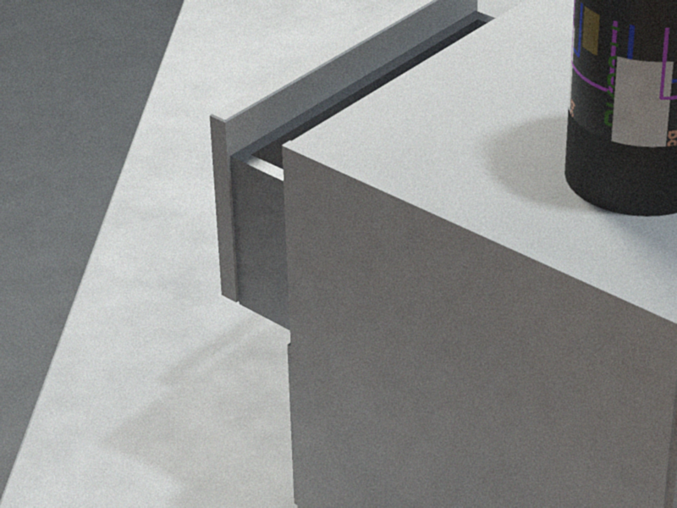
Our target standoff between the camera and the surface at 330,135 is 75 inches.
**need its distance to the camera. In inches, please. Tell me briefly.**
Roughly 40 inches from the viewpoint.

